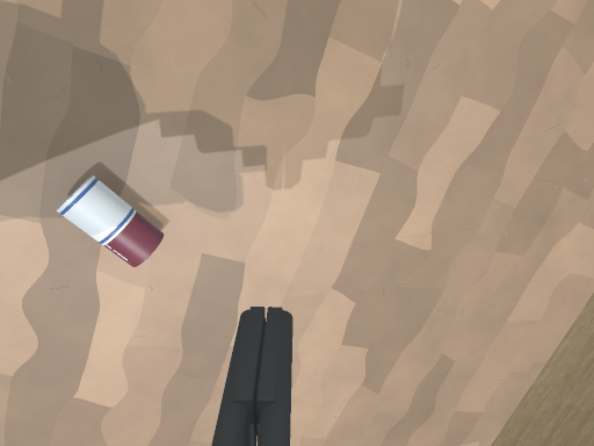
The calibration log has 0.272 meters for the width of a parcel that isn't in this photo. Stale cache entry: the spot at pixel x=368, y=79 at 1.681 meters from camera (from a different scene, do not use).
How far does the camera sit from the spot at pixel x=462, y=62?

0.239 meters

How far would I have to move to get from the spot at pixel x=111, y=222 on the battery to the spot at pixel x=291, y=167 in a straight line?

0.108 meters

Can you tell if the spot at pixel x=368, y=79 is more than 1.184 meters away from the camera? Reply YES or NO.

NO

